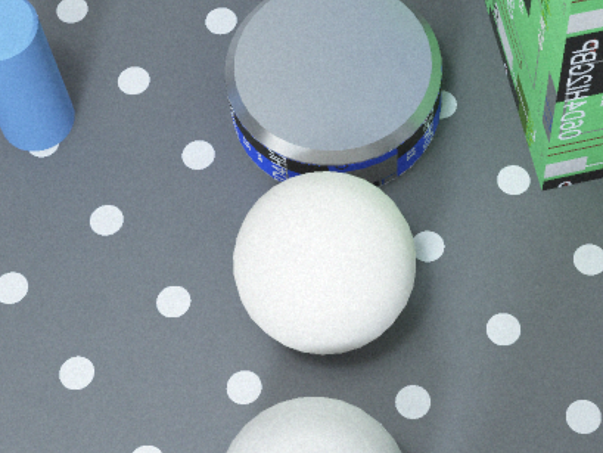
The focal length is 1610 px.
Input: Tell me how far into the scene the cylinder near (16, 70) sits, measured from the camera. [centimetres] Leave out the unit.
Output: 59.9
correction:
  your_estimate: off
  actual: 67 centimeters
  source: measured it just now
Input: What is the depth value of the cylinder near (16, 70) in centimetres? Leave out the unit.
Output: 67
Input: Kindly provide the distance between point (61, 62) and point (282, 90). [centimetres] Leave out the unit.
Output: 12
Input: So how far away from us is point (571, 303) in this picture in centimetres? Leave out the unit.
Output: 68.7
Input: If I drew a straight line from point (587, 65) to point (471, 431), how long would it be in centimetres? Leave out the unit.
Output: 16.1
